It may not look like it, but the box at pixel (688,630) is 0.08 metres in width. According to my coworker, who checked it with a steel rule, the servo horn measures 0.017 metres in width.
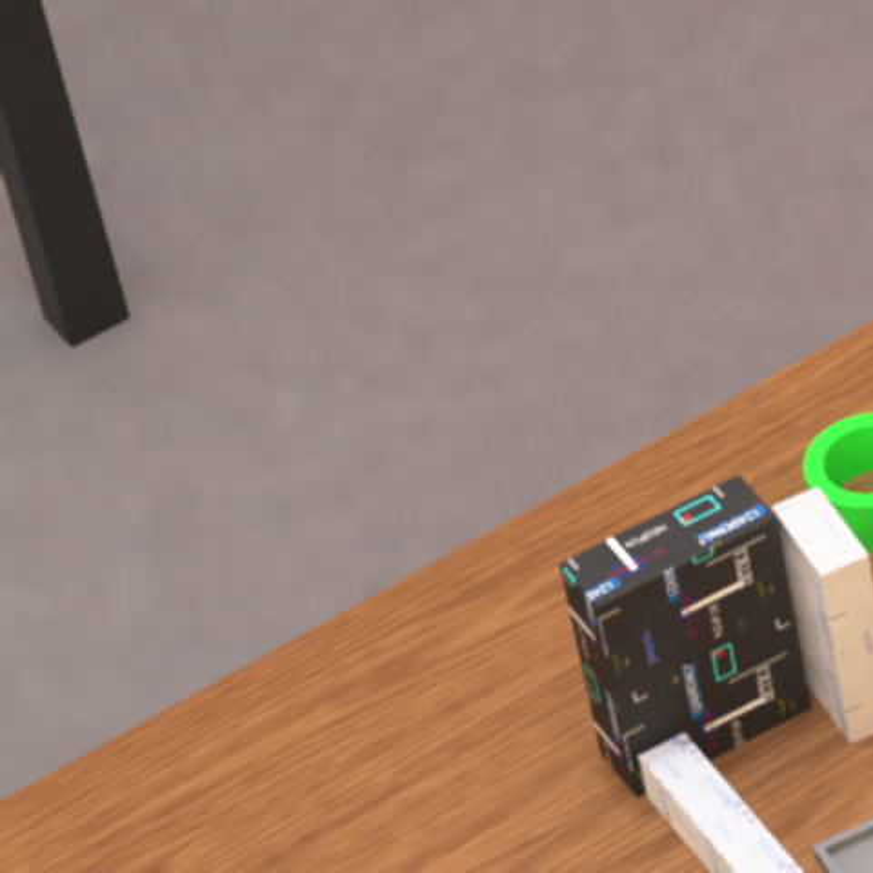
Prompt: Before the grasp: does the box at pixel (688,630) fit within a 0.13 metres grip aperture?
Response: Yes.

